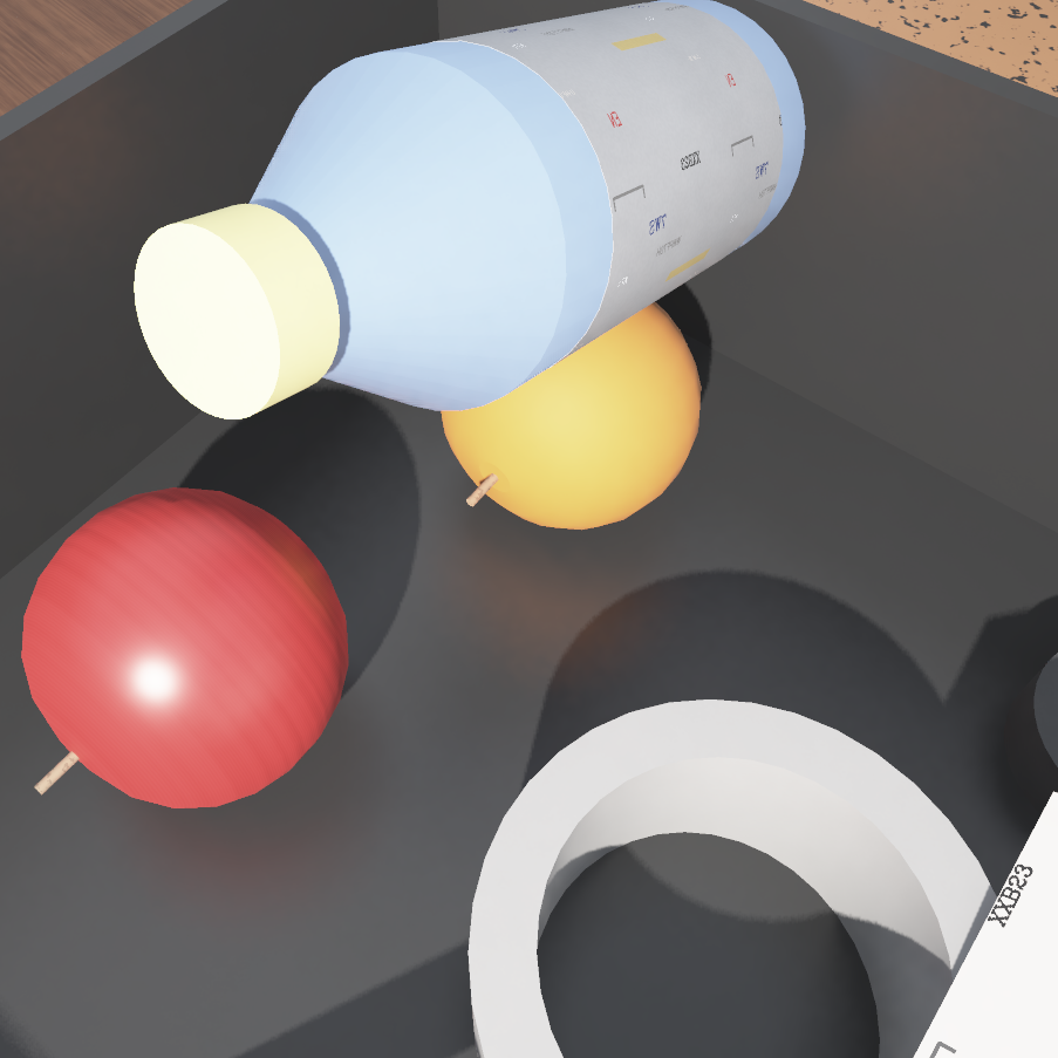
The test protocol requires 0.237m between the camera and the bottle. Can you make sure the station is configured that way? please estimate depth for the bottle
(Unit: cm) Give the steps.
Real size ≈ 6.1 cm
Edges: (437, 42), (506, 393)
Size in pixels = sqrt((506 - 437)^2 + (393 - 42)^2) = 358 px
Focal length ≈ 1110 px
Distance from the camera = focal length * real size / size in pixels = 1110 * 6.1 / 358 = 18.9 cm
